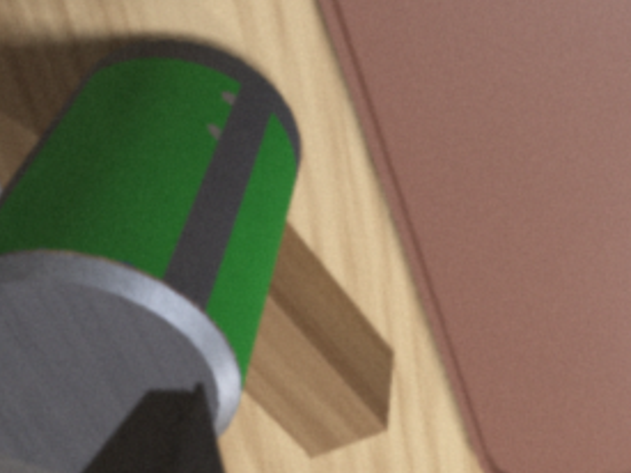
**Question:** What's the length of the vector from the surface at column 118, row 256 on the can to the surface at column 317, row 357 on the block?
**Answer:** Around 11.8 centimetres.

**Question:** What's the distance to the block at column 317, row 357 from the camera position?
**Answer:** Approximately 31.2 centimetres.

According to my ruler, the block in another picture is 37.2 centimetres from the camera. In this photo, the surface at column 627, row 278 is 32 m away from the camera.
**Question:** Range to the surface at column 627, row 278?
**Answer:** That 32 m doesn't fit this picture. I'd estimate 32.2 centimetres.

